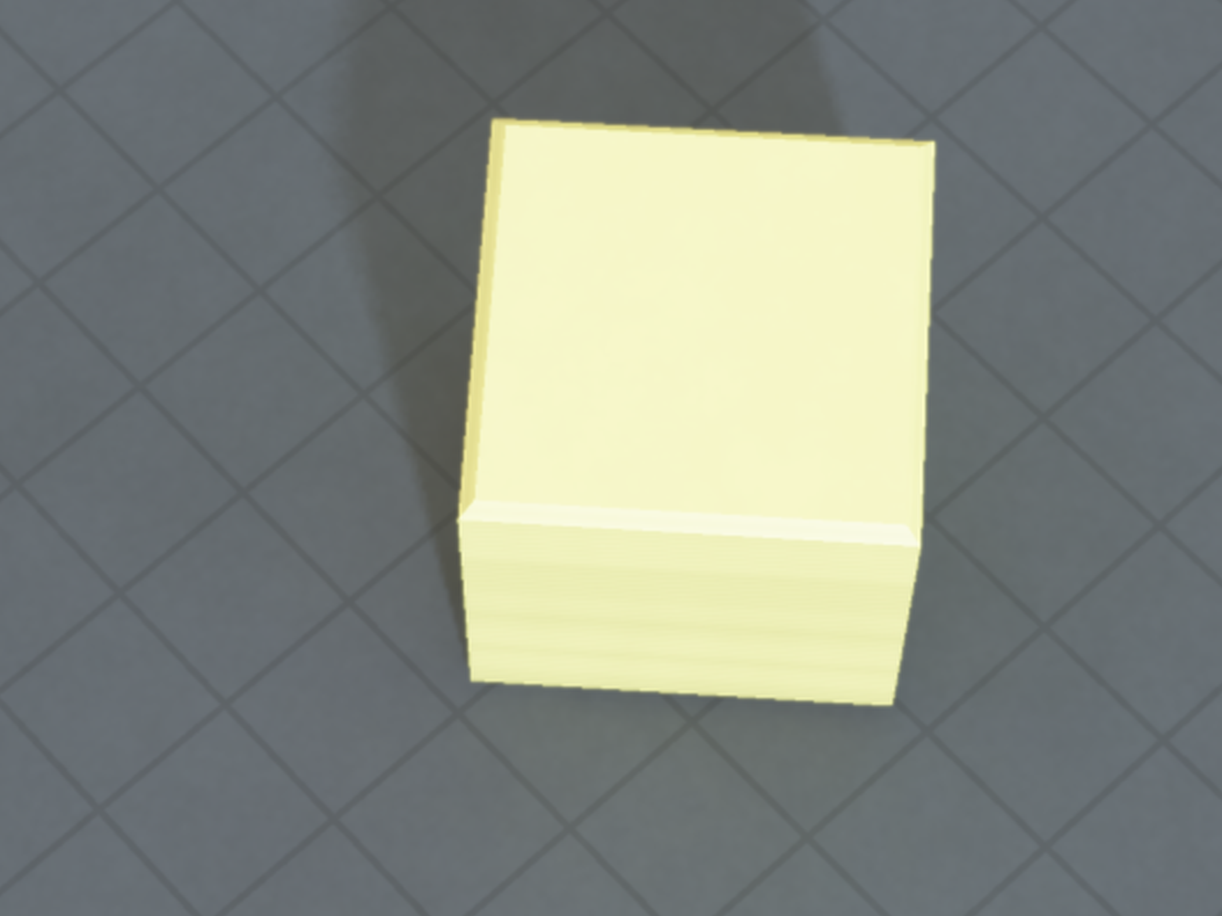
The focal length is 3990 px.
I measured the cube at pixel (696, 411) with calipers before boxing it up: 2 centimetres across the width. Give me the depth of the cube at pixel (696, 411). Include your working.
True size ~ 2.0 cm (given)
Opposite edges: (470, 399), (924, 424)
Size in the image = sqrt((924 - 470)**2 + (424 - 399)**2) = 455 px
Depth = focal length * true size / size in the image = 3990 * 2.0 / 455 = 17.5 cm
